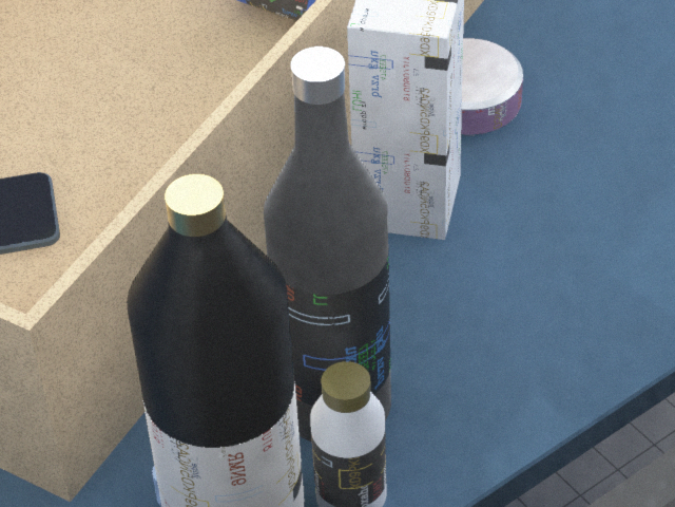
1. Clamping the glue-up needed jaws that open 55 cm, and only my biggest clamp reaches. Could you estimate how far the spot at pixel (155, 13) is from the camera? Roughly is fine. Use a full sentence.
The spot at pixel (155, 13) is at a depth of 152 cm.
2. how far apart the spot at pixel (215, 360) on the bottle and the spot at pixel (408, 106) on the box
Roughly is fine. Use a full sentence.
A straight line from the spot at pixel (215, 360) on the bottle to the spot at pixel (408, 106) on the box would be 35 cm long.
